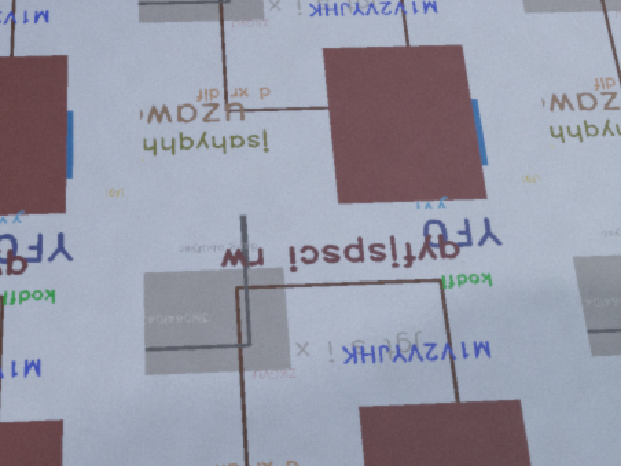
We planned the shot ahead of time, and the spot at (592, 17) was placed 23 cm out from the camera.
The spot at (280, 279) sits 20 cm from the camera.
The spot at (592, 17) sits 23 cm from the camera.
